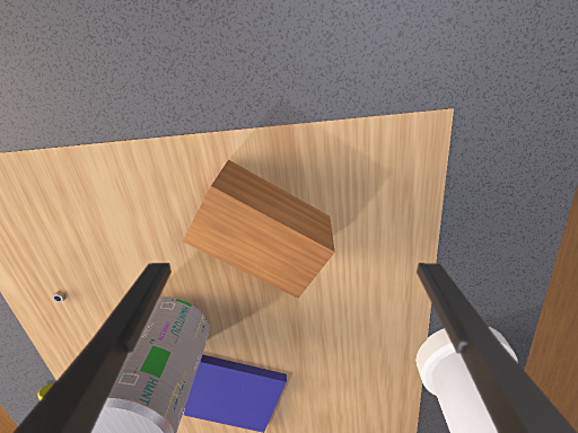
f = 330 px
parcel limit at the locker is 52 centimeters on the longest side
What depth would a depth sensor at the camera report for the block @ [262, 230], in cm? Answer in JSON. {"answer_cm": 22.1}
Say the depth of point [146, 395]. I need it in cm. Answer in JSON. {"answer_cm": 23.3}
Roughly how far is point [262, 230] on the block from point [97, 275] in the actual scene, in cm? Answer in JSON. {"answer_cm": 19.2}
